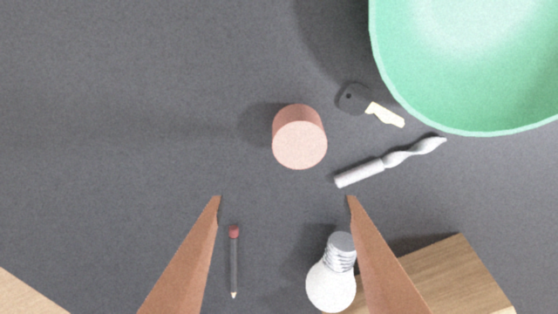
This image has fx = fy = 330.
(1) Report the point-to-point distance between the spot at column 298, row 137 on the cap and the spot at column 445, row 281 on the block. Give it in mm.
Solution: 178 mm.
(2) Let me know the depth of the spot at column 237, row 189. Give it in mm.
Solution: 266 mm.
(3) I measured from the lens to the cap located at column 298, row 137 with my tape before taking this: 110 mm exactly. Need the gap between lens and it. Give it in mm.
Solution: 110 mm.
